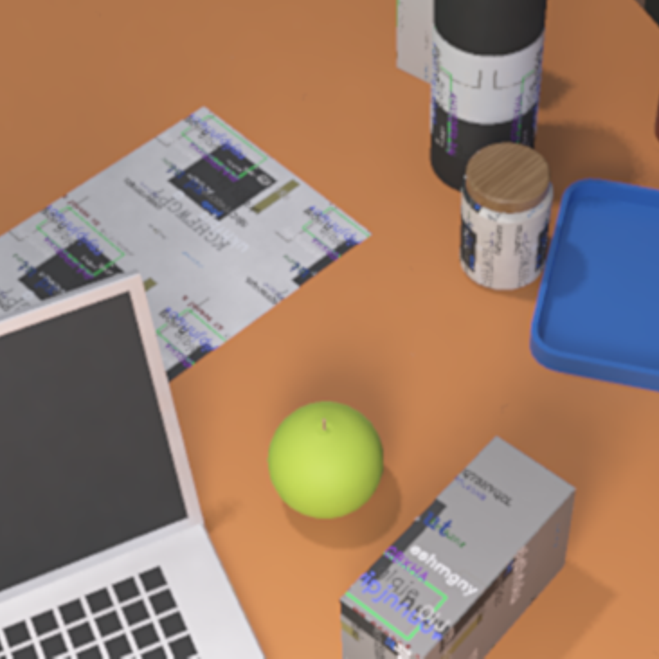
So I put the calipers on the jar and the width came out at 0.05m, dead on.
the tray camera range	0.97m
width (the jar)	0.05m
